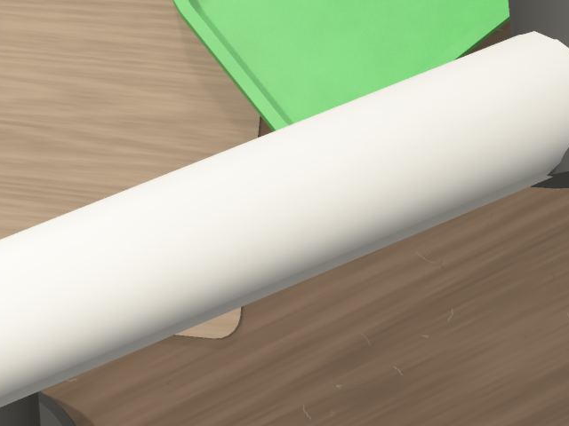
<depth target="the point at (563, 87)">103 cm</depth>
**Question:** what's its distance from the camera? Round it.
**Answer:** 103 cm.

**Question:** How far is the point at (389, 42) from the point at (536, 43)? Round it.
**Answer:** ~37 cm.

